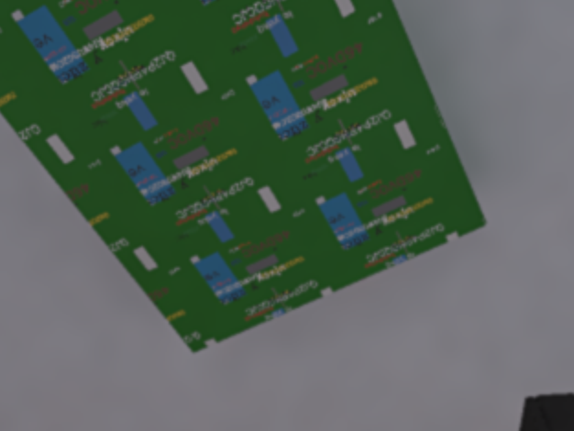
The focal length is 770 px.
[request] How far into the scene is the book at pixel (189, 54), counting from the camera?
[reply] 26.7 cm
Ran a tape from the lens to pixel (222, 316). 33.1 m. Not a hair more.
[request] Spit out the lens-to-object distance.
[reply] 33.1 m can't be right. It looks like about 33.1 cm.
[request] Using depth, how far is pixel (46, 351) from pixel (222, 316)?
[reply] 10.1 cm
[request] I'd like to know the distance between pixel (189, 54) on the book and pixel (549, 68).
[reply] 14.4 cm
